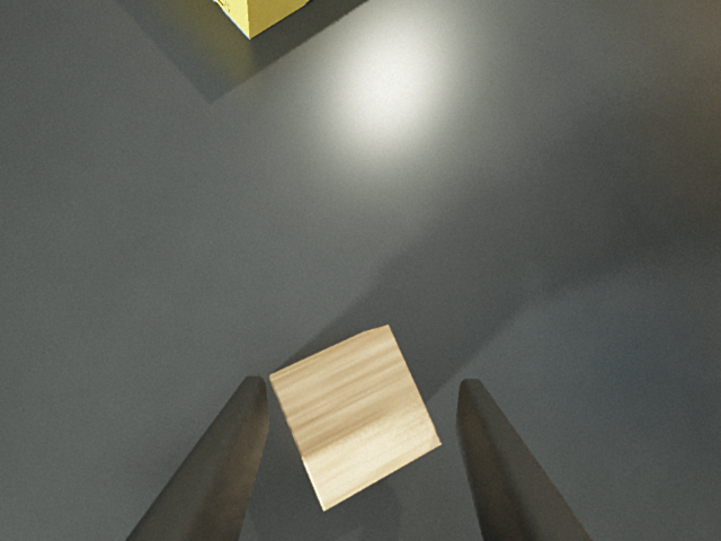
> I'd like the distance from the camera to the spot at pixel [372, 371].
11 cm.
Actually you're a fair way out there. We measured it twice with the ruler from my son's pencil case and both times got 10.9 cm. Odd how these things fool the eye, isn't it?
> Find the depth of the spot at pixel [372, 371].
10.9 cm.
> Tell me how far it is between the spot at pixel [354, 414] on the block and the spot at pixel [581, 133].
15.4 cm.
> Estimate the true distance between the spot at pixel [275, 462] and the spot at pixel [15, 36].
16.3 cm.
